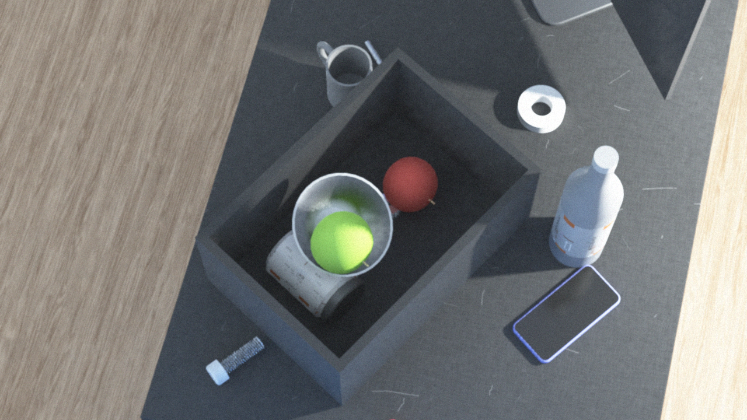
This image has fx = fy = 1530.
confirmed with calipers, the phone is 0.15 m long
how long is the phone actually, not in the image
It's 0.15 m long.
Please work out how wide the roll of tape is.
0.07 m wide.
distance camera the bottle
2.02 m from the camera.
